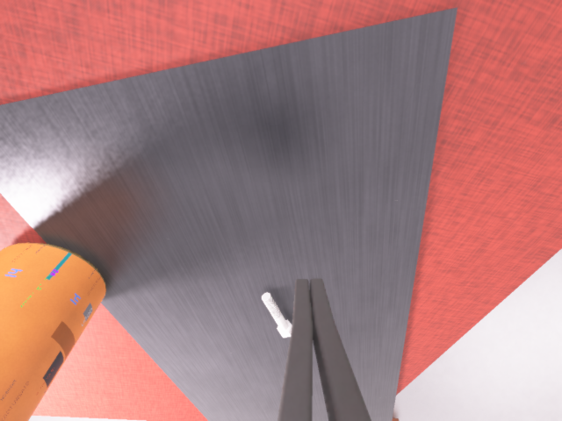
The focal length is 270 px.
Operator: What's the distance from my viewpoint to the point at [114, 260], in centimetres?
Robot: 19.8
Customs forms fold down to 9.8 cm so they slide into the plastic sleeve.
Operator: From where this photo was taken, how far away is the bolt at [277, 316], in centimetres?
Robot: 22.9
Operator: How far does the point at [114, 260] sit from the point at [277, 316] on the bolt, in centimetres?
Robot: 13.6
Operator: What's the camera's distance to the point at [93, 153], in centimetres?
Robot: 15.1
